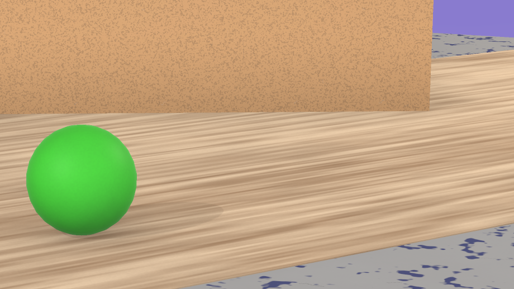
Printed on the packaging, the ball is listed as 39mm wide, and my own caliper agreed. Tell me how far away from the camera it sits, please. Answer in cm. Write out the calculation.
Physical size = 3.9 cm (as stated)
Edges: (26, 179), (136, 179)
Size in pixels = 136 − 26 = 110 px
Focal length ≈ 1800 px
Distance from the camera = focal length × physical size ÷ size in pixels = 1800 × 3.9 ÷ 110 = 63.8 cm
